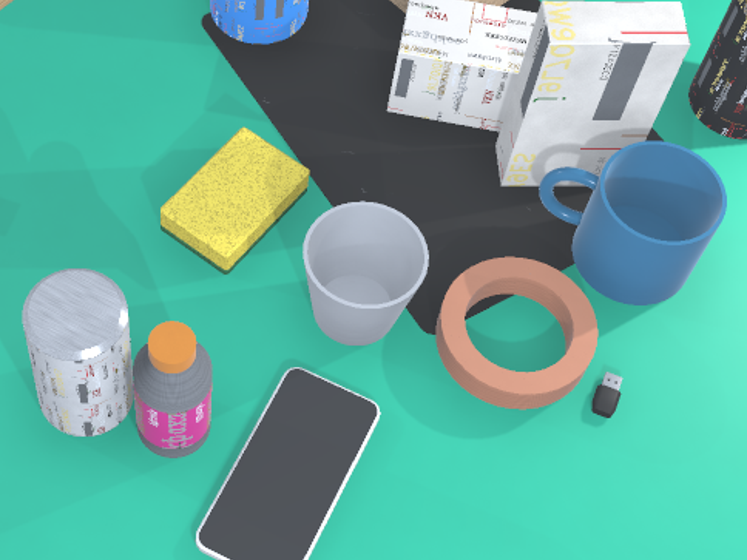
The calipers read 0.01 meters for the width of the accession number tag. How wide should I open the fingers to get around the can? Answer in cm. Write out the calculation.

Depth ≈ 88.6 cm
Edge pixels: (30, 357), (130, 348)
Apparent size = √((130 − 30)² + (357 − 348)²) = 100 px
Focal length ≈ 1420 px
Actual size = depth × apparent size / focal length = 88.6 × 100 / 1420 = 6.2 cm
